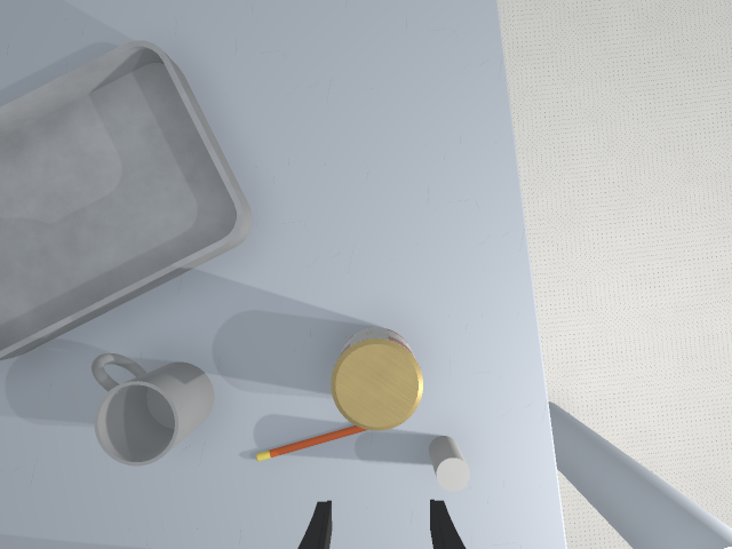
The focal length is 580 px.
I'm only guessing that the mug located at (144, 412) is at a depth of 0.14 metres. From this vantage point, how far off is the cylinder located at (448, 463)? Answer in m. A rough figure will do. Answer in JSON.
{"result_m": 0.5}
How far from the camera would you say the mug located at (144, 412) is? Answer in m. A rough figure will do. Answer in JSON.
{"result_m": 0.56}
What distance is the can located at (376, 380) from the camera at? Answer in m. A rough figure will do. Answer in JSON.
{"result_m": 0.46}
